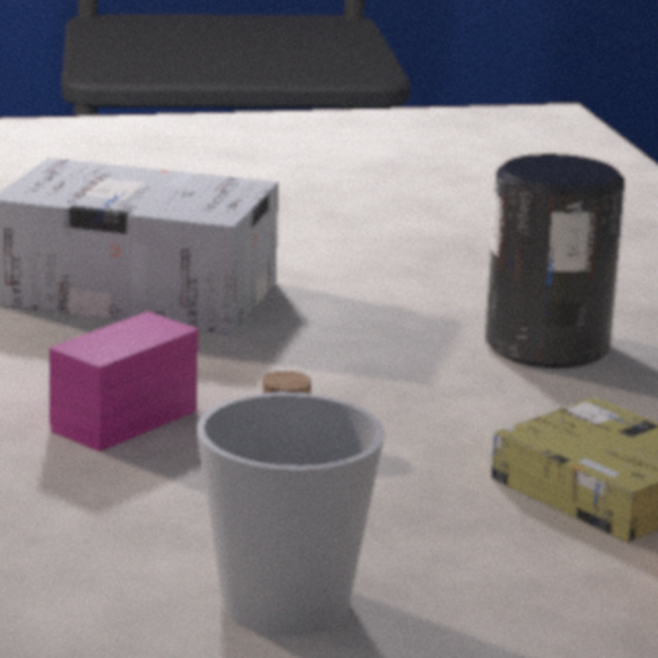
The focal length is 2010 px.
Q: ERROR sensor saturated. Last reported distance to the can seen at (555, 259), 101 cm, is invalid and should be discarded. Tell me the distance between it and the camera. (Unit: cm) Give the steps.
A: True span: about 12.6 cm
Opposite edges: (544, 368), (562, 152)
Apparent span = sqrt((562 - 544)^2 + (368 - 152)^2) = 217 px
Depth = focal length * true span / apparent span = 2010 * 12.6 / 217 = 116.7 cm
